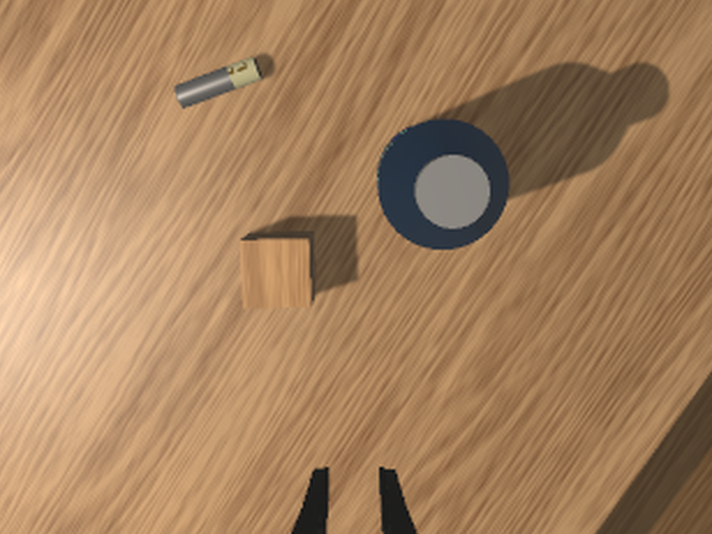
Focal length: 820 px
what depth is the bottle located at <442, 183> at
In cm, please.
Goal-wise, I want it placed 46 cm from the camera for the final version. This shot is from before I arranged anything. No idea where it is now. About 33.7 cm.
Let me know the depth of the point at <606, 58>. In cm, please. About 48.1 cm.
